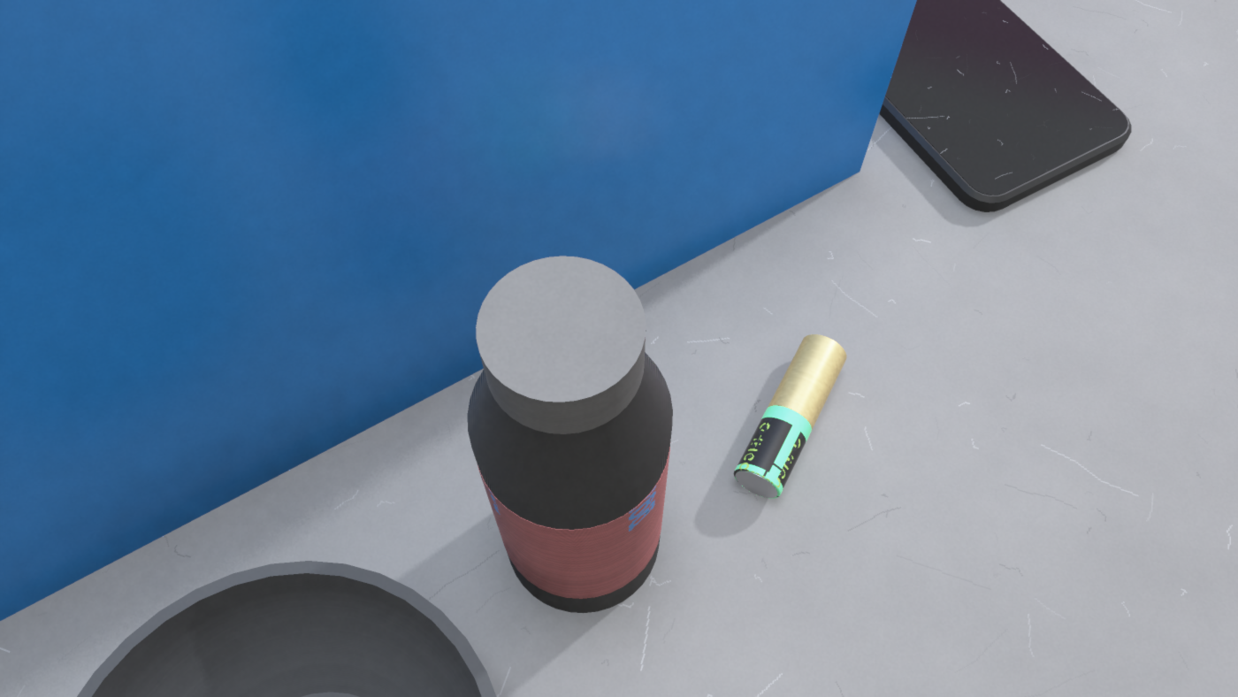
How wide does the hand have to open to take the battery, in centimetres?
approximately 1.4cm
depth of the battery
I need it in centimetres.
approximately 27.1cm
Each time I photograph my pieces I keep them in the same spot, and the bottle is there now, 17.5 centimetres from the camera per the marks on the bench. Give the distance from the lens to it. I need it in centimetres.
17.5cm
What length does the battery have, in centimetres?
approximately 5.3cm
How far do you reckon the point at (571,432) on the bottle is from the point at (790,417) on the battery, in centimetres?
approximately 11.6cm
